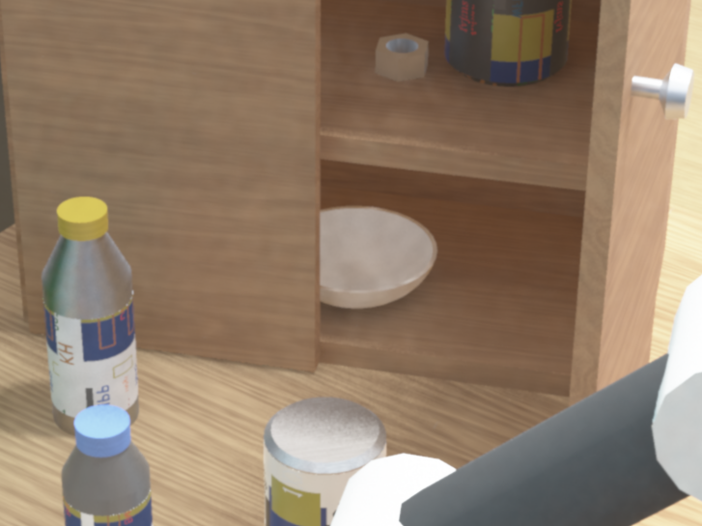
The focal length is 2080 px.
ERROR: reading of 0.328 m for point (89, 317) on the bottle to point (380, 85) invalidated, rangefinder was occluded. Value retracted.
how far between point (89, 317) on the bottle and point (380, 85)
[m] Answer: The segment joining point (89, 317) on the bottle and point (380, 85) has a length of 0.245 m.
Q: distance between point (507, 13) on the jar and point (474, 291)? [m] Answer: The Euclidean distance from point (507, 13) on the jar to point (474, 291) measures 0.211 m.
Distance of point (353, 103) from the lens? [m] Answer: Along the camera's viewing axis, point (353, 103) is 1.321 m out.
